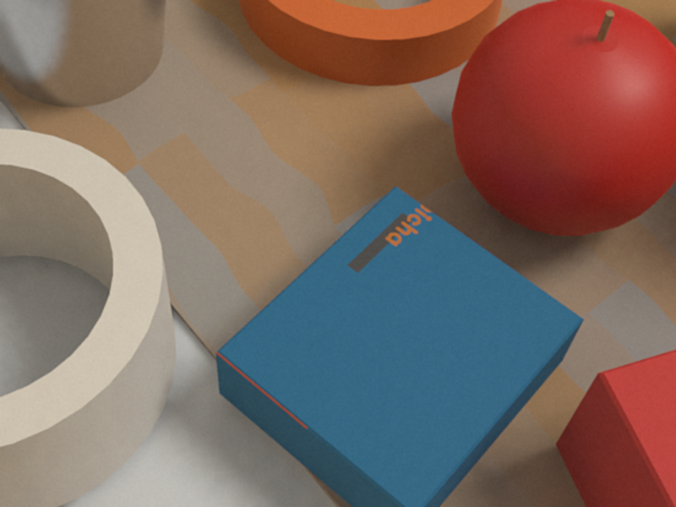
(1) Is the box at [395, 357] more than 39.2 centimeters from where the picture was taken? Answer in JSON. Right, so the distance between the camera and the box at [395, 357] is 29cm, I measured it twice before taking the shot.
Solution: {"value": false}
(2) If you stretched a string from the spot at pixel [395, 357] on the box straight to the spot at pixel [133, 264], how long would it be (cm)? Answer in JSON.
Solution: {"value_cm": 7.8}
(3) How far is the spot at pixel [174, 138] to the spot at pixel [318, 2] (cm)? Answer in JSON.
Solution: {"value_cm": 7.3}
